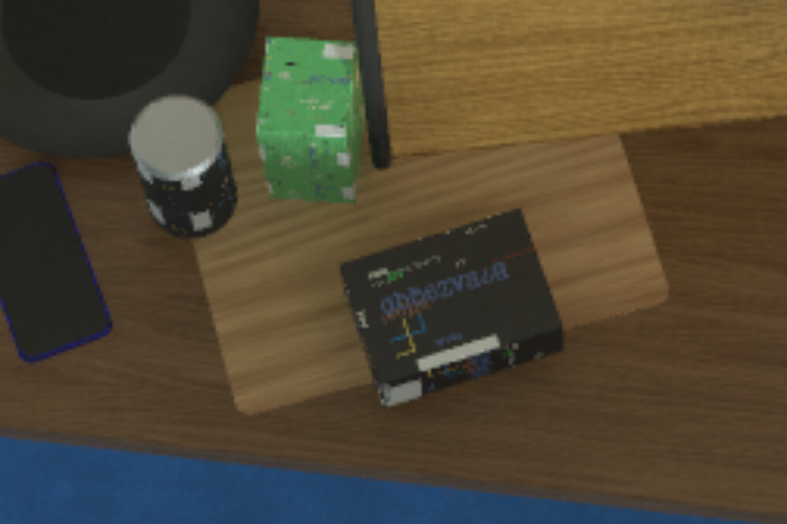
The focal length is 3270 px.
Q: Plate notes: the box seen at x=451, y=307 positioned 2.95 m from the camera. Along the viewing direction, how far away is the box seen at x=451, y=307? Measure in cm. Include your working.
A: Depth = 295.0 cm (as stated)
No estimate is needed, so the answer is 295.0 cm.
